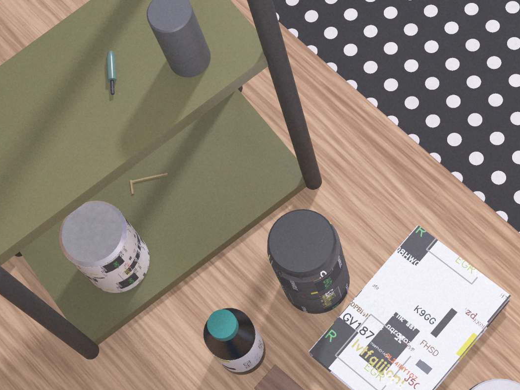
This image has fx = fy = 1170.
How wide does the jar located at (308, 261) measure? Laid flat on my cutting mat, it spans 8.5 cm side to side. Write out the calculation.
Physical size = 8.5 cm (your figure)
No estimate is needed, so the answer is 8.5 cm.
